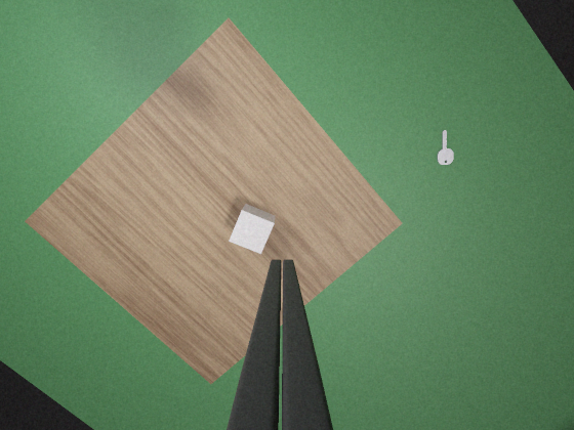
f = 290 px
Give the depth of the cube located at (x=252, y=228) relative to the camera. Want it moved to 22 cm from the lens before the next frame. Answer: 38.1 cm.
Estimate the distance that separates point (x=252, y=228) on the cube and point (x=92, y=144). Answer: 25 cm.
